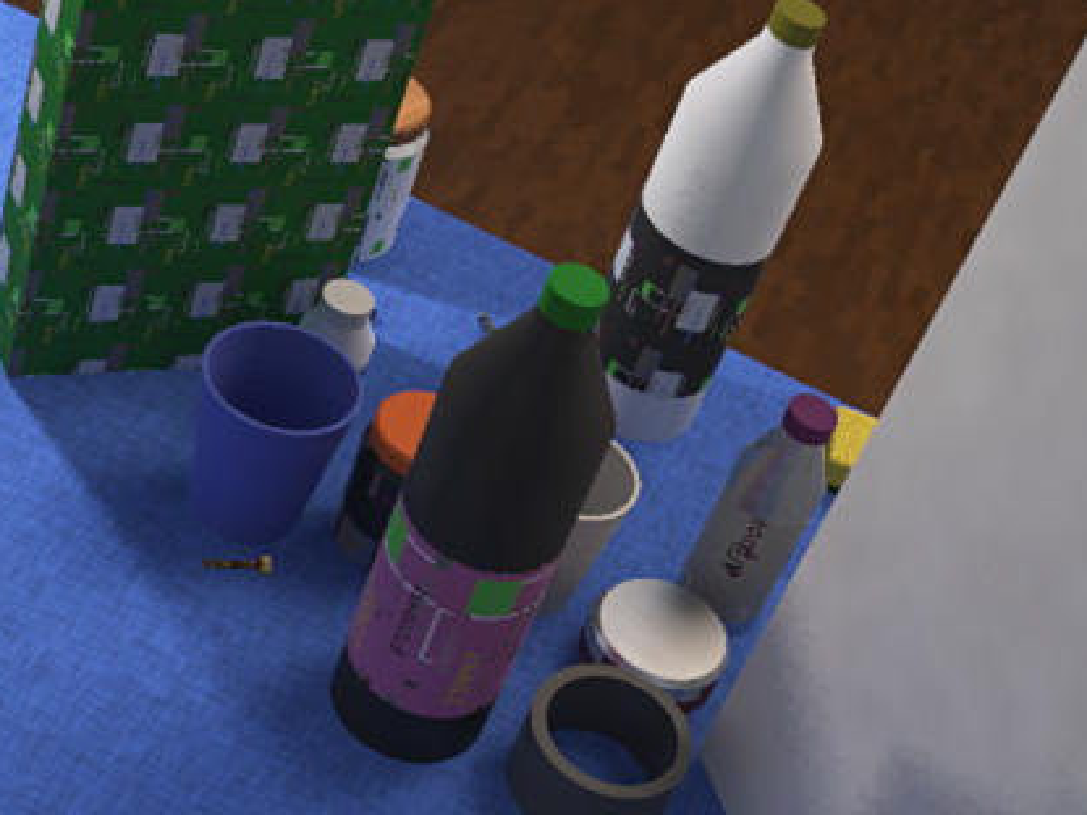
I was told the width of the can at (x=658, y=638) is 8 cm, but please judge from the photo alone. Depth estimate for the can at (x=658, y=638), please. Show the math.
Physical size: about 8.3 cm
Opposite edges: (592, 606), (722, 670)
Apparent size = sqrt((722 - 592)^2 + (670 - 606)^2) = 145 px
Focal length: about 2360 px
Distance = focal length * physical size / apparent size = 2360 * 8.3 / 145 = 135.1 cm
